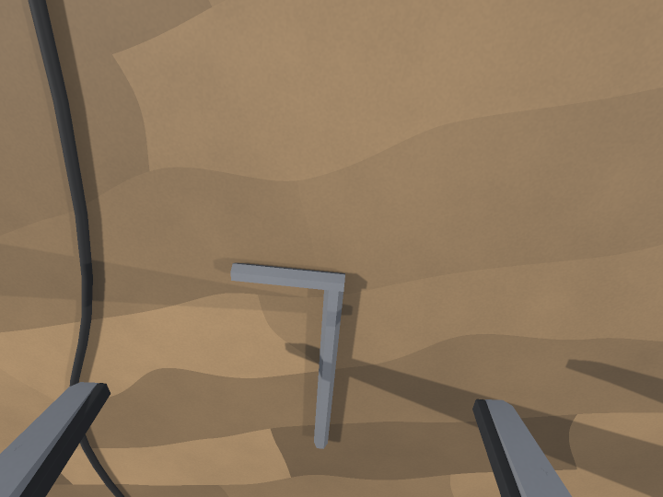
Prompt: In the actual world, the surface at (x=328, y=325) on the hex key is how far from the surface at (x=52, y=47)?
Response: 9.5 centimetres.

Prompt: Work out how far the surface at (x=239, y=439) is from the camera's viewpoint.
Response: 16.1 centimetres.

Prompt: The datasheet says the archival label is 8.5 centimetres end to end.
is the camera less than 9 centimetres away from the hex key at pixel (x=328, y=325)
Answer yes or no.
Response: No.

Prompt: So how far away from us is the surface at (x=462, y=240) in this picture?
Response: 9.9 centimetres.

